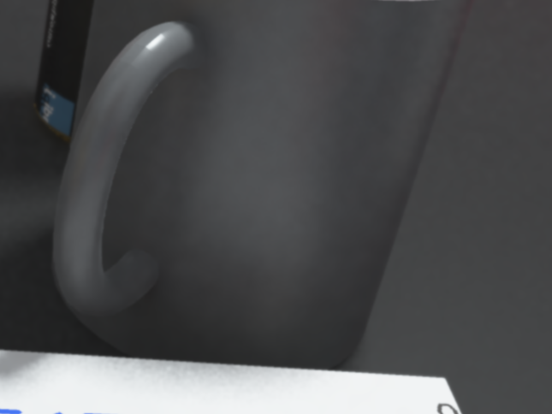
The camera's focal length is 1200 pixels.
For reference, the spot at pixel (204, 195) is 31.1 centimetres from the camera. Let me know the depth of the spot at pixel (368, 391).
Depth: 30.5 centimetres.

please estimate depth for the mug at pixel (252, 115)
29.8 centimetres from the camera.

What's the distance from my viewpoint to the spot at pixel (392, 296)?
The depth is 40 centimetres.

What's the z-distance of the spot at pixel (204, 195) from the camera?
31.1 centimetres.

